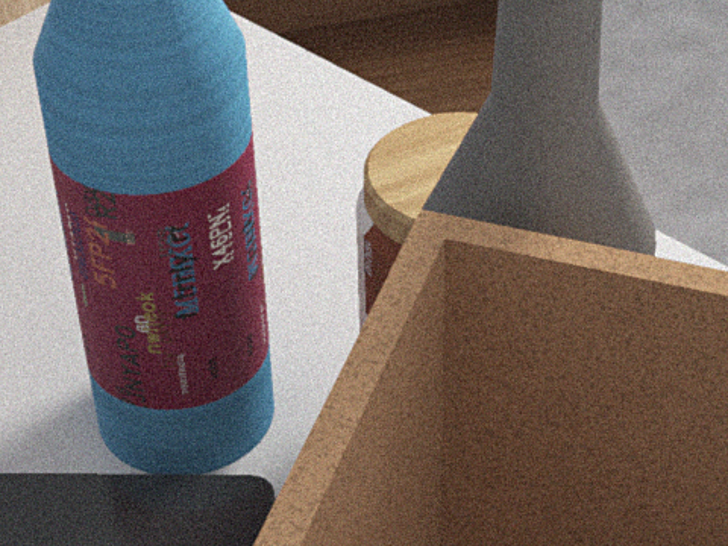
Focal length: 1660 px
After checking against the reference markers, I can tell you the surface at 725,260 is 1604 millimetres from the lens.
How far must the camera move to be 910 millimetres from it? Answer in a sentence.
That would be 694 millimetres.
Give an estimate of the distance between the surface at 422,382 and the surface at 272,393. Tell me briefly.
Straight line: 199 millimetres.
